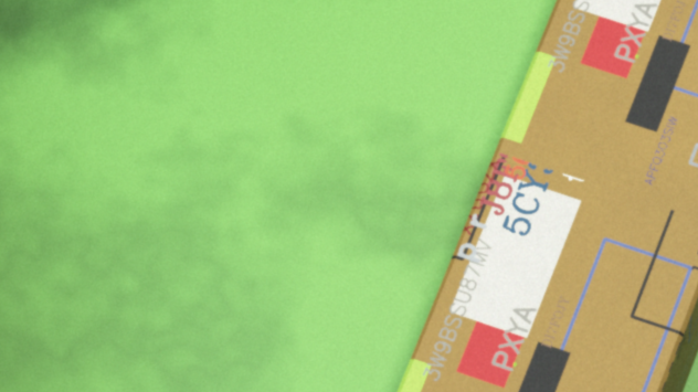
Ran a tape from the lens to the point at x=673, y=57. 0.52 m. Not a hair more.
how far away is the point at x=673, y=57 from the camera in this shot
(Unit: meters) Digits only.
0.52
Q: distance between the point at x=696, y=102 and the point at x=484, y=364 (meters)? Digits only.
0.048
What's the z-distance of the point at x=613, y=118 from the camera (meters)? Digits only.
0.517
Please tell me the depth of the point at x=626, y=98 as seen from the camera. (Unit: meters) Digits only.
0.518
